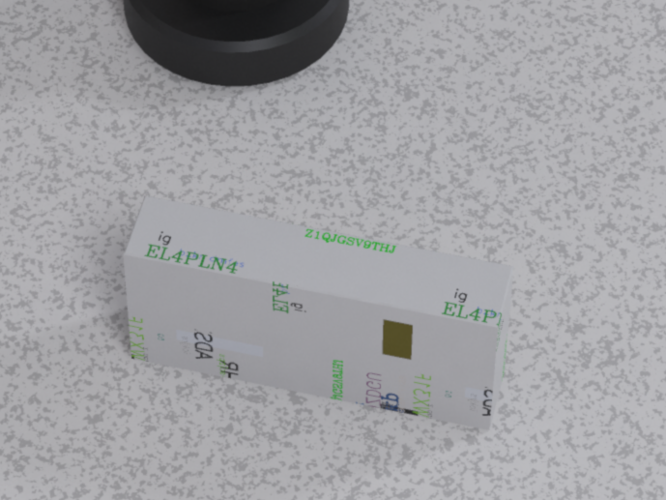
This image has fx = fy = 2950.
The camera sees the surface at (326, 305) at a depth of 1.39 meters.
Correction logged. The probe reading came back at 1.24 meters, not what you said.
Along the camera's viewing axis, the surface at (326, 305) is 1.24 meters out.
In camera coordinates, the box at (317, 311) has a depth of 1.25 meters.
